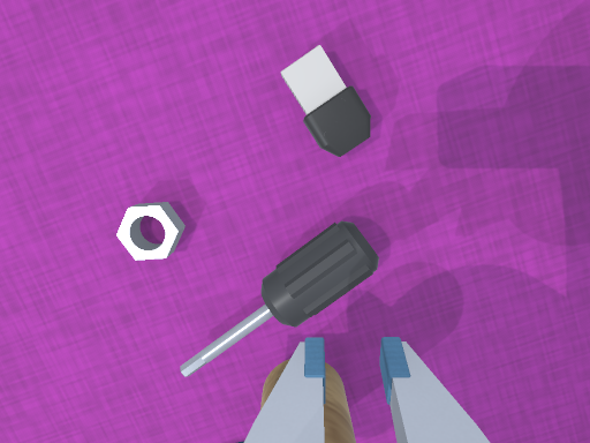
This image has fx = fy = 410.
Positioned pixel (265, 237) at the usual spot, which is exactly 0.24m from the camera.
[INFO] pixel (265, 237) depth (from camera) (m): 0.24
